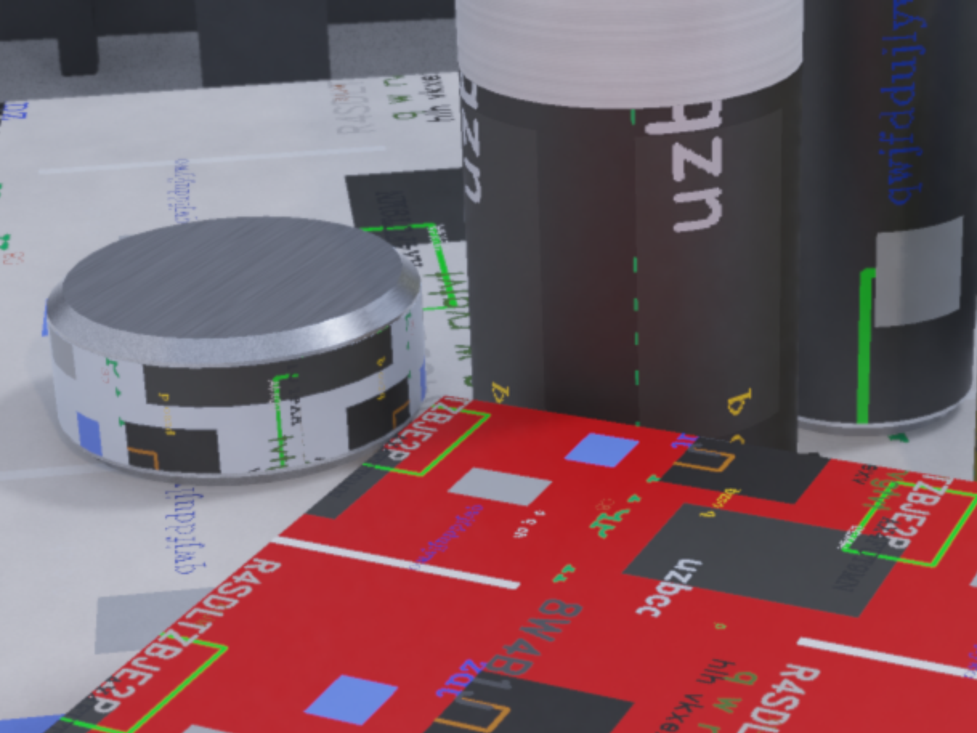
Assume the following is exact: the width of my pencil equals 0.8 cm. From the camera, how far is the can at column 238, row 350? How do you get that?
Real size: about 8.3 cm
Edge pixels: (51, 364), (424, 337)
Apparent size = sqrt((424 - 51)^2 + (364 - 337)^2) = 374 px
Focal length: about 2500 px
Distance = focal length * real size / apparent size = 2500 * 8.3 / 374 = 55.5 cm
